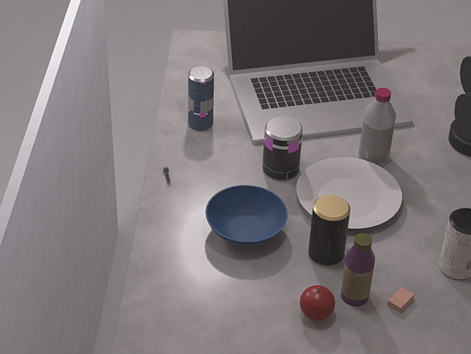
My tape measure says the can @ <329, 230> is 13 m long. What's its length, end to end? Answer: About 13 cm, going by the photo. Is 13 m a typo?
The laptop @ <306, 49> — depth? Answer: 232 cm
